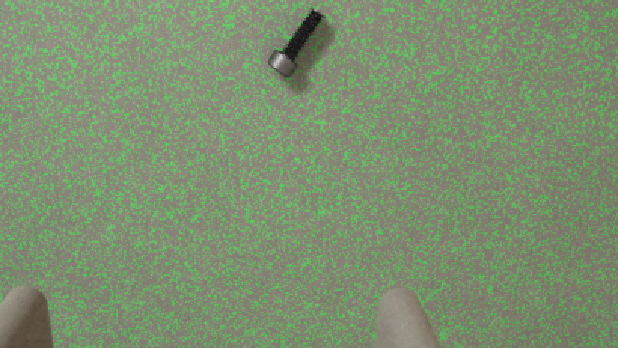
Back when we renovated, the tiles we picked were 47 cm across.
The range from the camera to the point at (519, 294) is 48 cm.
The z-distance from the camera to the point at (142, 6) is 38.8 cm.
